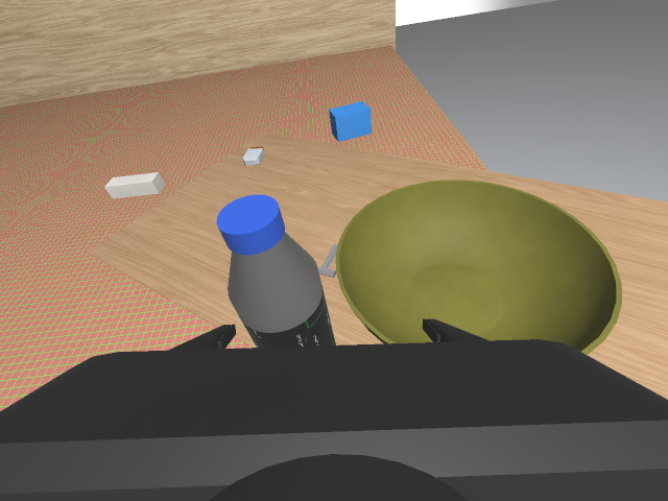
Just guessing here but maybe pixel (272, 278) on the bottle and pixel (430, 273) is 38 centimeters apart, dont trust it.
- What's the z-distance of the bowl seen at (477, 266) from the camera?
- Around 30.7 centimeters
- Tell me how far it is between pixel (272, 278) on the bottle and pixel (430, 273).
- Around 19 centimeters
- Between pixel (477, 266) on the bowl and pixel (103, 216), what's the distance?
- Around 48.7 centimeters
